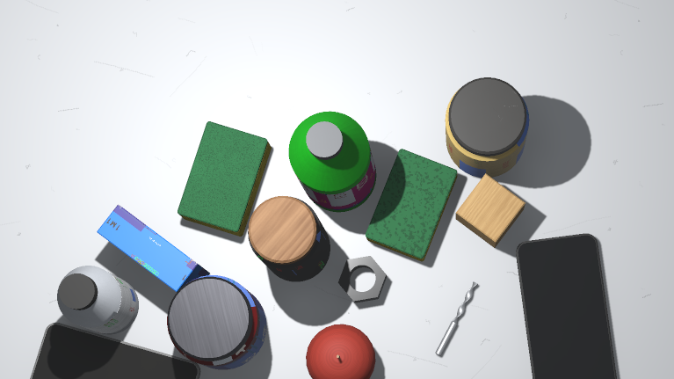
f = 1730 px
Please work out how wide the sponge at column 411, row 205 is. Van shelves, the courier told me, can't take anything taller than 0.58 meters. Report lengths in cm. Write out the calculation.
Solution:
Depth ≈ 158.1 cm
Opposite edges: (382, 193), (440, 216)
Size in pixels = sqrt((440 - 382)^2 + (216 - 193)^2) = 62 px
True size = depth * size in pixels / focal length = 158.1 * 62 / 1730 = 5.7 cm
